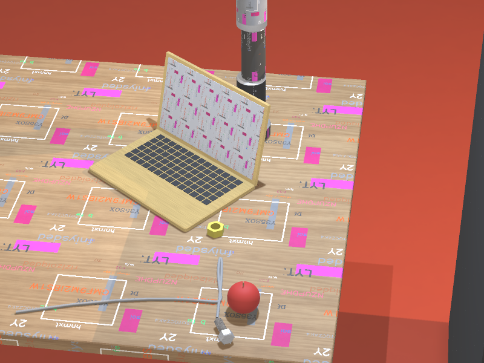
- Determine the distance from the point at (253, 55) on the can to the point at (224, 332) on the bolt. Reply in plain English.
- About 0.68 m, straight-line.
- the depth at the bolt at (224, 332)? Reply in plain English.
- Roughly 2.39 m.
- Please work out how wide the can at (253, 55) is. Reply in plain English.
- It measures about 0.05 m.
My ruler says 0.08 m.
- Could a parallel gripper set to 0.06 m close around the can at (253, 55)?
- No.
